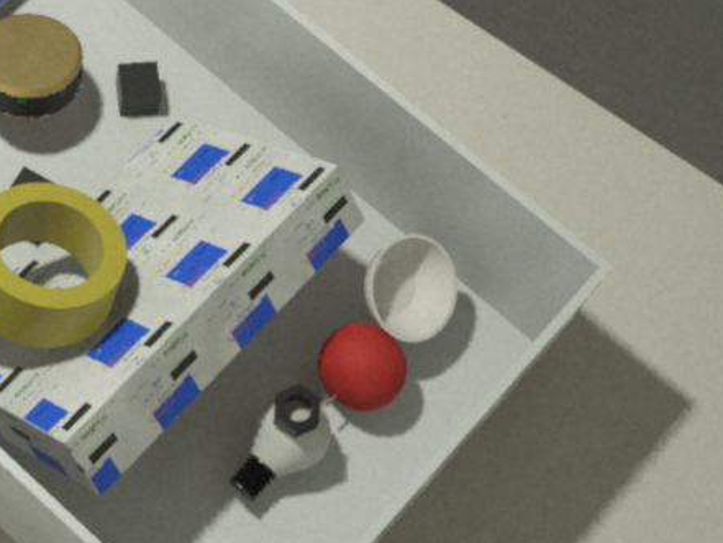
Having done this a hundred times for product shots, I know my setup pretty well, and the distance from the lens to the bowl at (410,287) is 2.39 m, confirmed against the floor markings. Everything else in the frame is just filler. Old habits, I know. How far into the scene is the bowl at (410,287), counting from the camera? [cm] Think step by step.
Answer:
Distance ≈ 239.0 cm (given)
So the depth is 239.0 cm.
